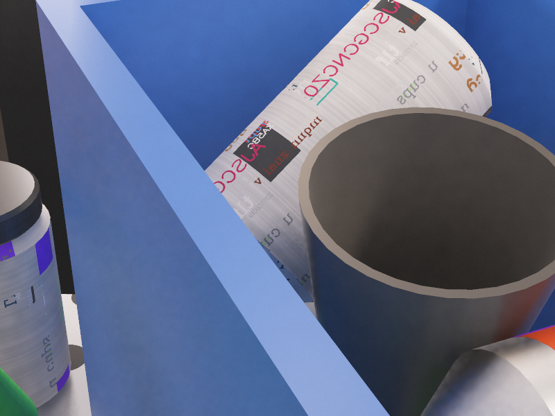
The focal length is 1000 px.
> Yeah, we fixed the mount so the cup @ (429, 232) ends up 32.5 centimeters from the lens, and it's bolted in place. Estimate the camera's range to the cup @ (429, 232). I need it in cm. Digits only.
32.5
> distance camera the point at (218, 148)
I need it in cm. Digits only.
42.1
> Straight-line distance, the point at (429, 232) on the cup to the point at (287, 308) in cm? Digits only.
12.7
